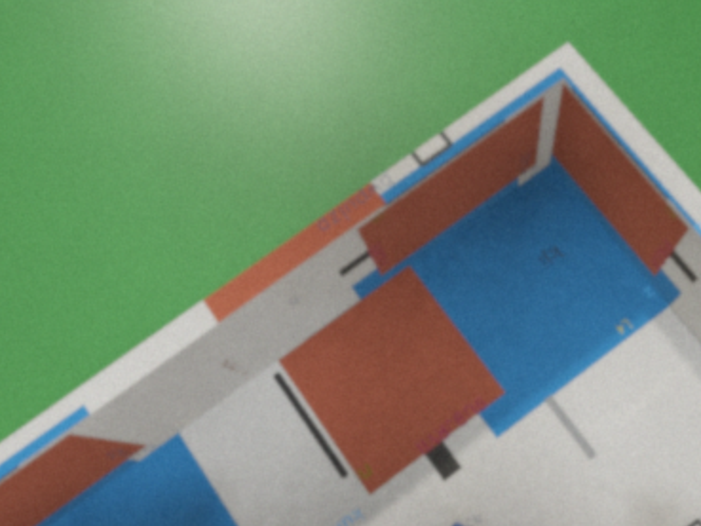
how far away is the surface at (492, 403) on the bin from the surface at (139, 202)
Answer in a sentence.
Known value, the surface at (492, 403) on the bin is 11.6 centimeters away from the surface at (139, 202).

That's given as 11.6 centimeters.

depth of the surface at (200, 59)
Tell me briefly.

27.5 centimeters from the camera.

